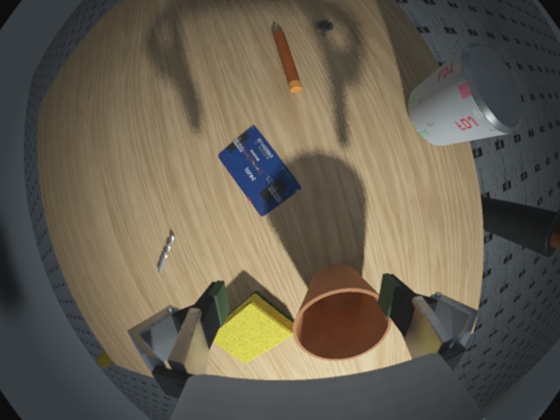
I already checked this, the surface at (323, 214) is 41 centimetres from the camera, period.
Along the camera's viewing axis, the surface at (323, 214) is 41 centimetres out.
